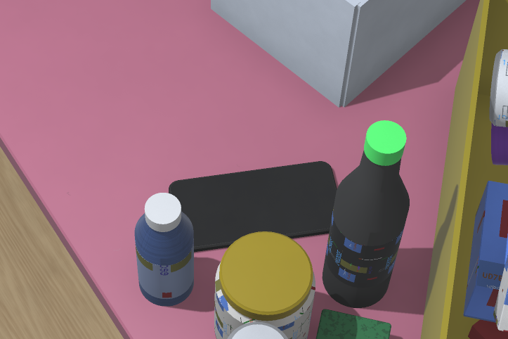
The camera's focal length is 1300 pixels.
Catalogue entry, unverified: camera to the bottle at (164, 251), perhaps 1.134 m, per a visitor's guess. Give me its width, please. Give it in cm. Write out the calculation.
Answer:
Distance: about 109.0 cm
Opposite edges: (135, 249), (193, 249)
Size in pixels = 193 - 135 = 58 px
Physical size = distance * size in pixels / focal length = 109.0 * 58 / 1300 = 4.9 cm
